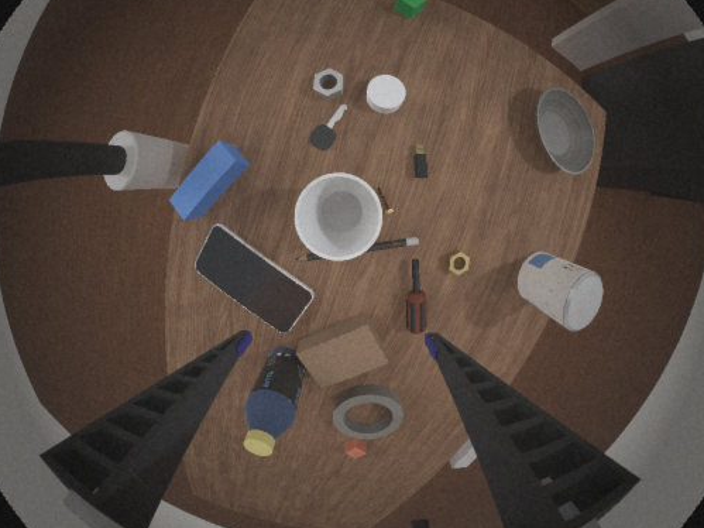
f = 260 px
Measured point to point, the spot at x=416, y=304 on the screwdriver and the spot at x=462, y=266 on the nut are 7.5cm apart.
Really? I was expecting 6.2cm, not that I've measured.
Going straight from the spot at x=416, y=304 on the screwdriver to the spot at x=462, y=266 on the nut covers 7.5cm.
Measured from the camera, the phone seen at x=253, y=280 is 31cm away.
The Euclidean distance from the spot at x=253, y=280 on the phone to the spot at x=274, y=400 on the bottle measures 14.6cm.
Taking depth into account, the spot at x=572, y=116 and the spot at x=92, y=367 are 287.9cm apart.
